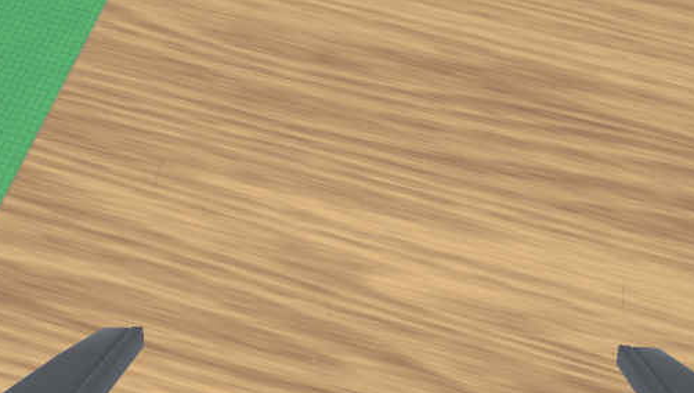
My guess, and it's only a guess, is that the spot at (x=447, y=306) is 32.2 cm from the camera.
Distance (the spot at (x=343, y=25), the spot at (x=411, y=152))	6.6 cm
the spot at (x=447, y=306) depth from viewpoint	25.5 cm
